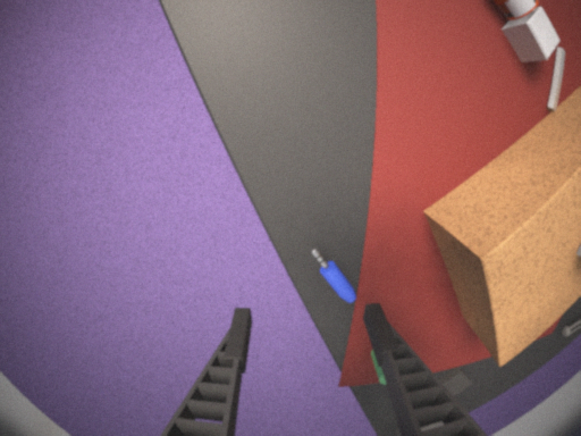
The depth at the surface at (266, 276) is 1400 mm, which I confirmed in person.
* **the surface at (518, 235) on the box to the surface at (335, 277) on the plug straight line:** 127 mm
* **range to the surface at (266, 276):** 1400 mm
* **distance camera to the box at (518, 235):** 114 mm
